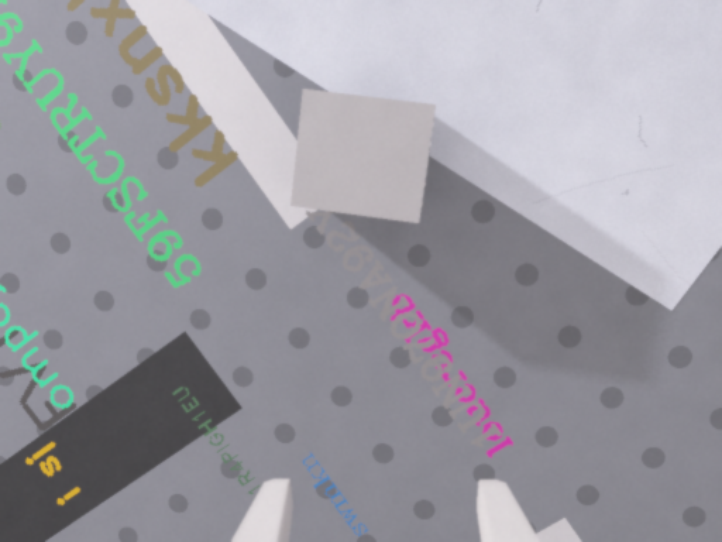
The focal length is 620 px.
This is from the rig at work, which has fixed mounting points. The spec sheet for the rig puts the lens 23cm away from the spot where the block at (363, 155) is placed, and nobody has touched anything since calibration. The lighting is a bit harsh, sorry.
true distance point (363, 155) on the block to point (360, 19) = 8cm
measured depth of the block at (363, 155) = 23cm
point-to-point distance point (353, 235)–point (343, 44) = 8cm
